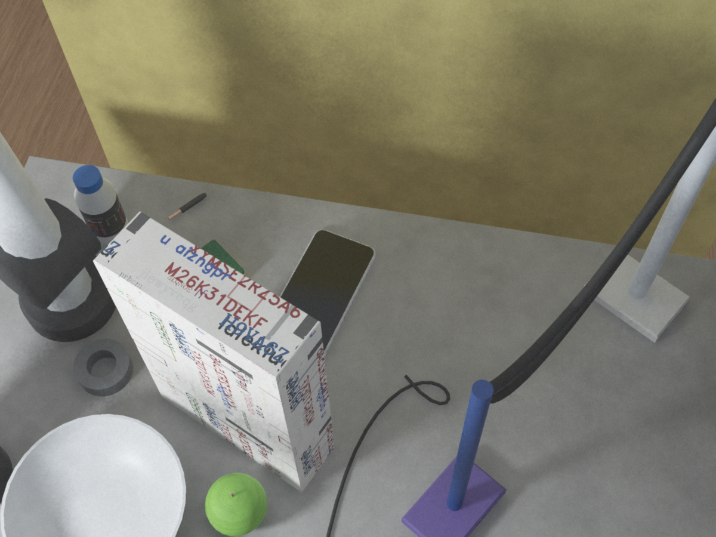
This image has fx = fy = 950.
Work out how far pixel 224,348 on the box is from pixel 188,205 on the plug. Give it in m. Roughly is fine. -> Approximately 0.43 m.
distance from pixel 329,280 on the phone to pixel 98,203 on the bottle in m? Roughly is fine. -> Just about 0.27 m.
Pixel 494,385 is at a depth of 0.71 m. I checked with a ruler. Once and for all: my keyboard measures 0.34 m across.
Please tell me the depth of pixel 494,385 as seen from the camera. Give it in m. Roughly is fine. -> No need to estimate: it's 0.71 m.
